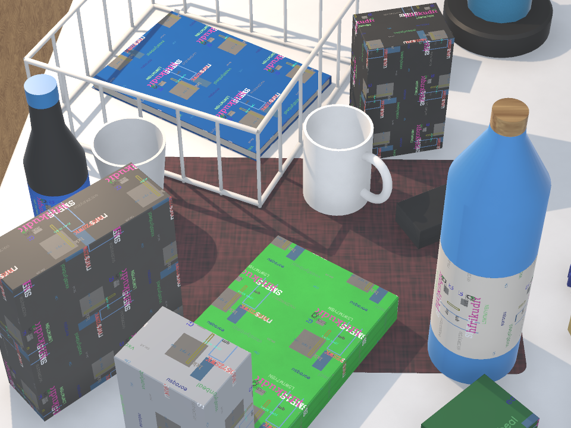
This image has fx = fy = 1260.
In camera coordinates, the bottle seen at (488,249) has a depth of 42 inches.
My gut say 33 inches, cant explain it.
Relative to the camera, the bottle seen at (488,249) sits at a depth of 42 inches.
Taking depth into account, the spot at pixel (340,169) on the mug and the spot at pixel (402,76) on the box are 5 inches apart.
